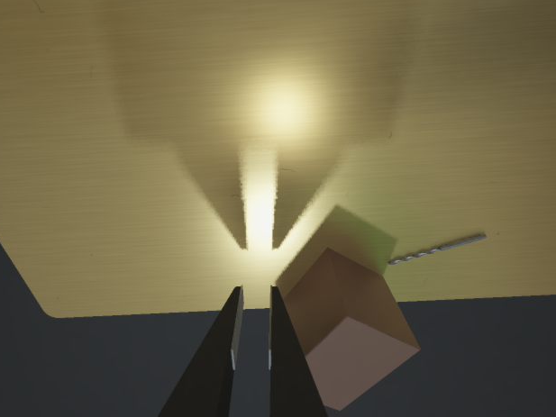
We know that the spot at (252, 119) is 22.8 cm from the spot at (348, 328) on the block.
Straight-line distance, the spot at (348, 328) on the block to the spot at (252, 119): 22.8 cm.
